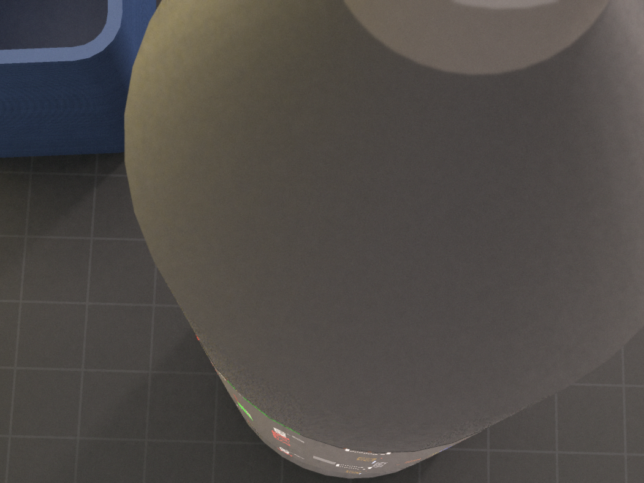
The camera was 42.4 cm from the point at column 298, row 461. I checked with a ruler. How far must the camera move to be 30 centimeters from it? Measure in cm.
12.4 centimeters
